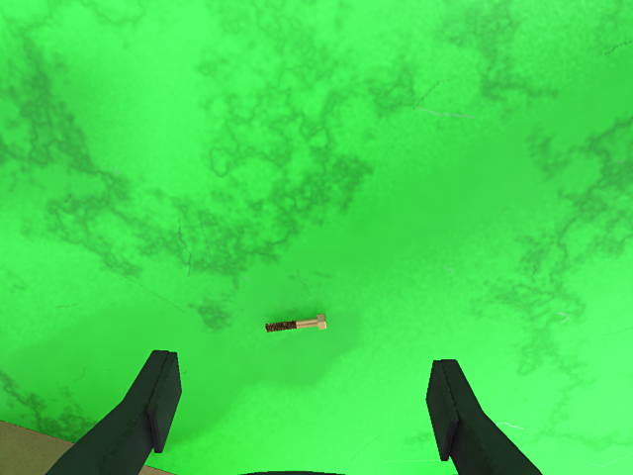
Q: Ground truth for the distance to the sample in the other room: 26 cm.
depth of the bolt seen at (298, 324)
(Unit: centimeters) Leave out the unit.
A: 15.7
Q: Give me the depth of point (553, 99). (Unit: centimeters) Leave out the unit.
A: 12.6
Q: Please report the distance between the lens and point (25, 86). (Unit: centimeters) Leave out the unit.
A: 12.8
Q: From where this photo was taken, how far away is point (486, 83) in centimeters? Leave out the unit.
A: 12.5
